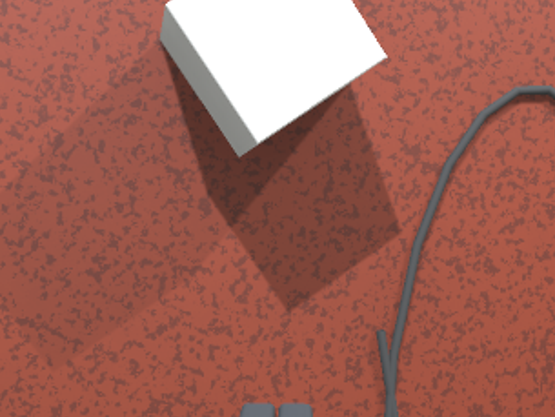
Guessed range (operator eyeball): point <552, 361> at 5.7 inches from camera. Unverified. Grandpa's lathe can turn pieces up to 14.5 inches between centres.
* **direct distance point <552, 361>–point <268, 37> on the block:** 6.1 inches
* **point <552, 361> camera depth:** 12.5 inches
